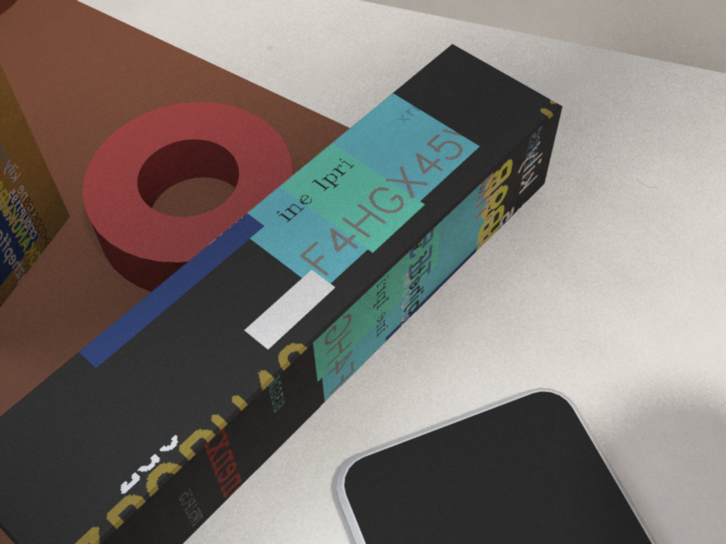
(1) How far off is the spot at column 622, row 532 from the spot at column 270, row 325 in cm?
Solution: roughly 10.4 cm
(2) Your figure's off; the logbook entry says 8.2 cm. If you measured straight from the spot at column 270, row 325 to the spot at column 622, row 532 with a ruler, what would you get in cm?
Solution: 8.2 cm
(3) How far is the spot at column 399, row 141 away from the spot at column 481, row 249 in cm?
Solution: roughly 3.8 cm
